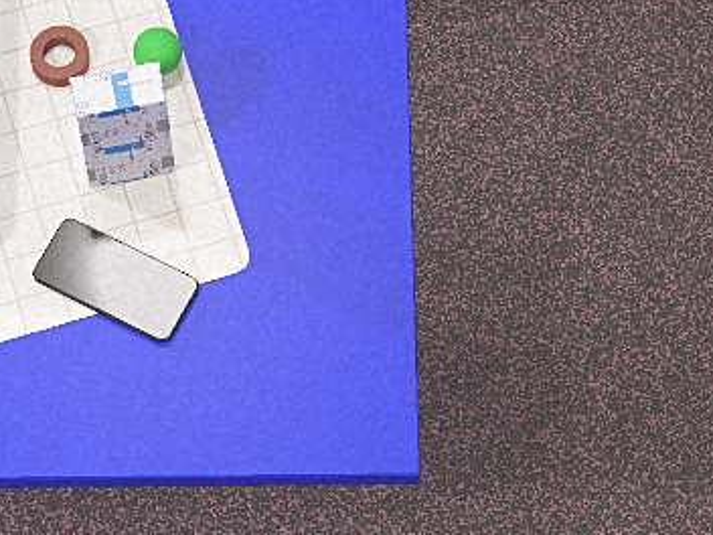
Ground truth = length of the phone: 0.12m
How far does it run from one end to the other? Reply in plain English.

The span of the phone along its longest direction is 0.12m.

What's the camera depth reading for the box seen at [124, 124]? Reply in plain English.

The box seen at [124, 124] has a depth from the camera of 2.27m.

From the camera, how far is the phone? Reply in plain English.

The z-distance from the camera to the phone is 2.32m.

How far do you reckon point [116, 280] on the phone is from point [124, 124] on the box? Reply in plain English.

The distance from point [116, 280] on the phone to point [124, 124] on the box is 0.13m.

